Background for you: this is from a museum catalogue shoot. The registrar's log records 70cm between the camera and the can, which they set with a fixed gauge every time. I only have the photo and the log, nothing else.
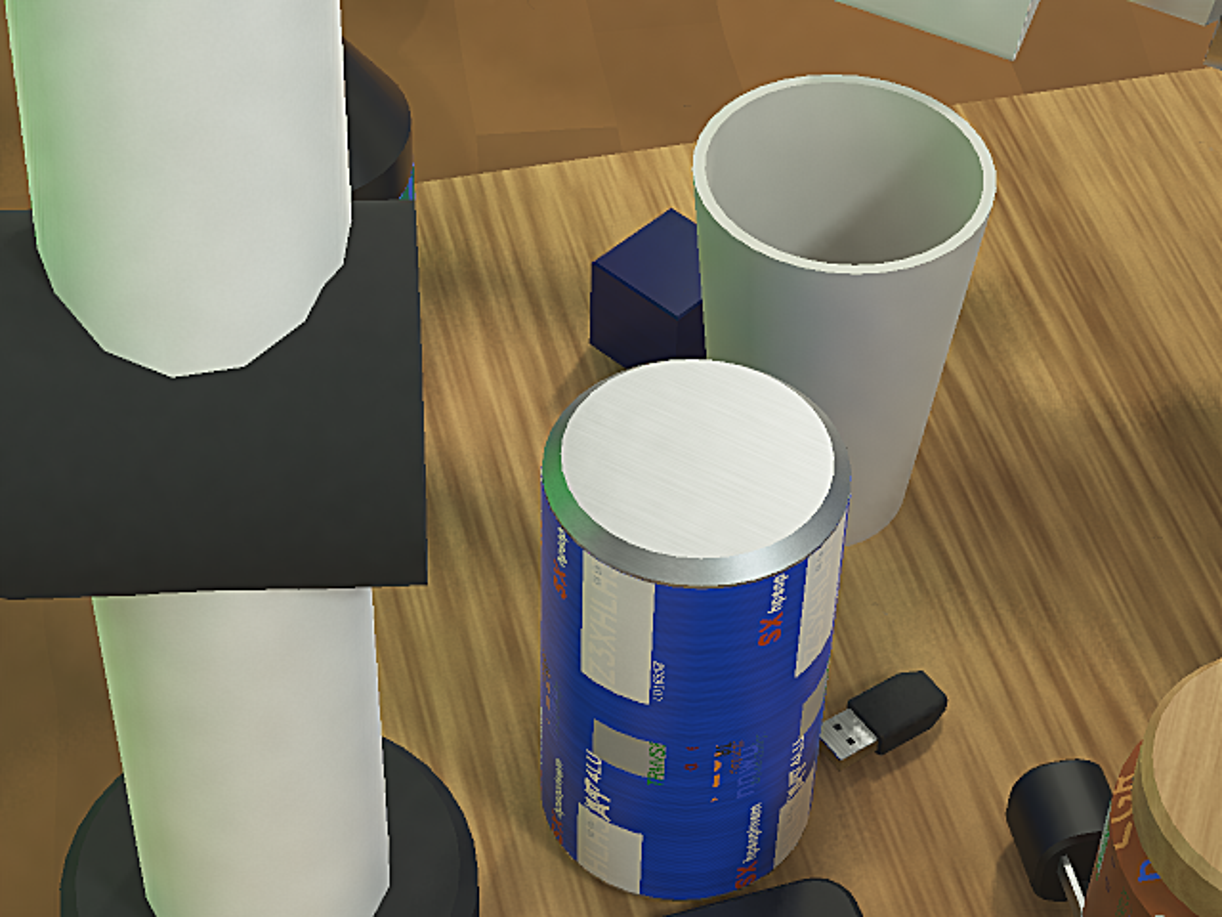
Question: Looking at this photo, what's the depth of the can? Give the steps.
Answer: Distance ≈ 70.0 cm (as stated)
So the depth is 70.0 cm.
